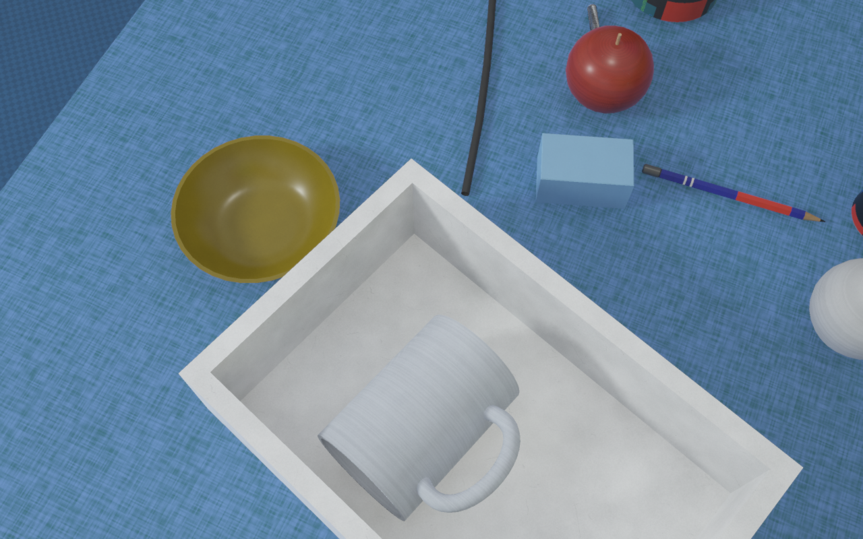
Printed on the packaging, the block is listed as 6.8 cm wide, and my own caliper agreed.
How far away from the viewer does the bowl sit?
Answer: 63.9 cm
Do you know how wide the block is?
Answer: 6.8 cm
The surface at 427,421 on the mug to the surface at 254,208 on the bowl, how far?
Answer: 22.8 cm
